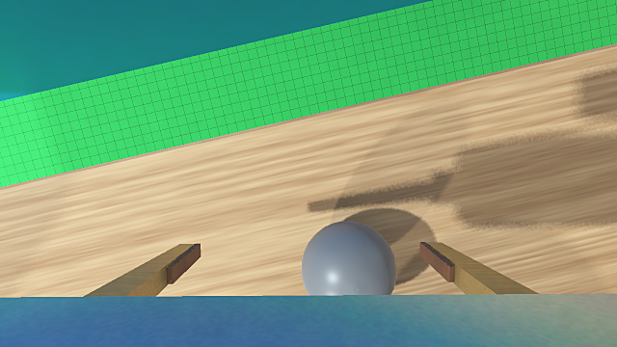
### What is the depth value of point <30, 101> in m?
Maybe 0.92 m.

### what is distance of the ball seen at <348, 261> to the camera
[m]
0.17 m.

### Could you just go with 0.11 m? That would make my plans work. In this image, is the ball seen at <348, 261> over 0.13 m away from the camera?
Yes

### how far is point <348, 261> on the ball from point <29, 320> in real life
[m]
It's about 0.14 m.

